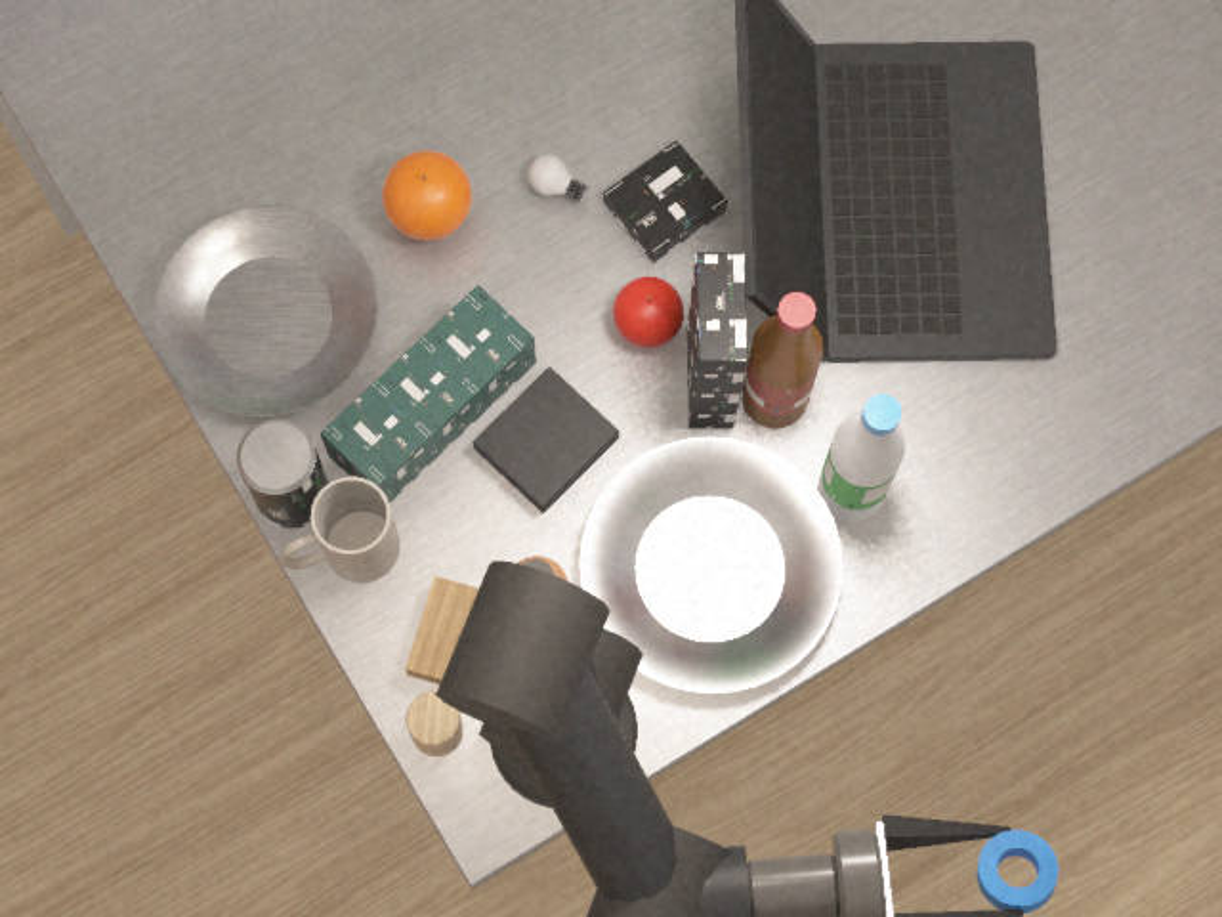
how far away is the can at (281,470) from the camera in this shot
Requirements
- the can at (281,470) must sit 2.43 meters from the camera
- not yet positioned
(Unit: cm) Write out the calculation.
Actual span: about 6.1 cm
Edges: (251, 490), (318, 456)
Apparent span = sqrt((318 - 251)^2 + (490 - 456)^2) = 75 px
Focal length: about 2380 px
Distance from the camera = focal length * actual span / apparent span = 2380 * 6.1 / 75 = 193.6 cm
